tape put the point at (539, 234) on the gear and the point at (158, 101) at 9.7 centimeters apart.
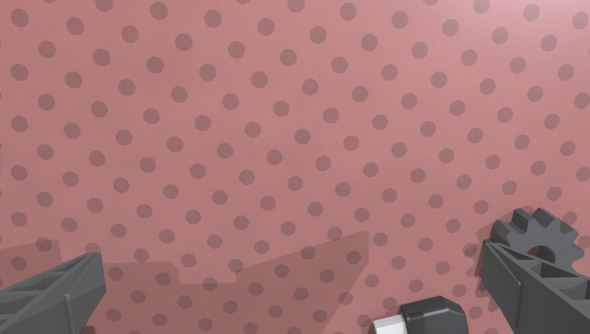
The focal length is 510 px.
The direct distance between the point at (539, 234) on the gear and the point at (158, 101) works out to 9.7 centimeters.
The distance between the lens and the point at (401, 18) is 11.7 centimeters.
